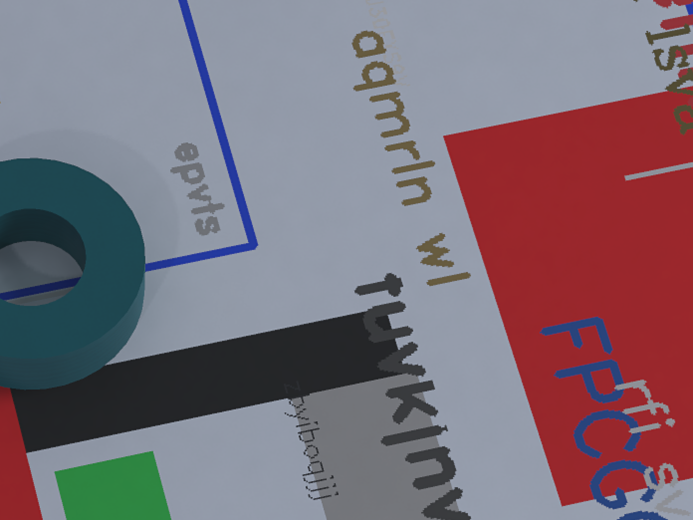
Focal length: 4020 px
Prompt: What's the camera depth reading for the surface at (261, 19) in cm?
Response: 121.7

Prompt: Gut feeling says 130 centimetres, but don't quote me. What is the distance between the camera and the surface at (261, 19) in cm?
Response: 121.7

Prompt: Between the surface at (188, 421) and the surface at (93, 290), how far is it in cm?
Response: 4.6

